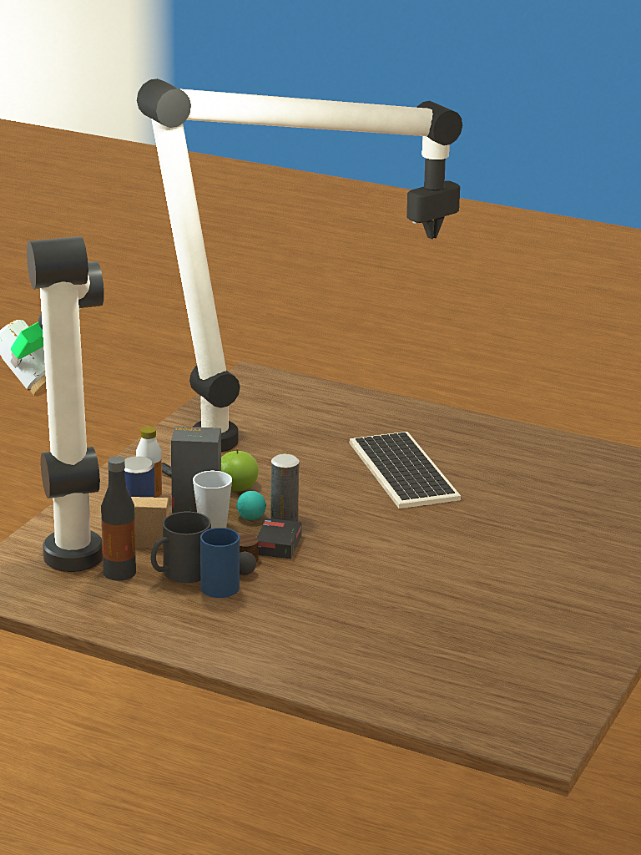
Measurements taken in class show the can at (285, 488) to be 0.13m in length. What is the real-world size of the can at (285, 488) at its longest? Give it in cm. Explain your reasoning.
Real size = 13.0 cm, as given
No estimate is needed, so the answer is 13.0 cm.
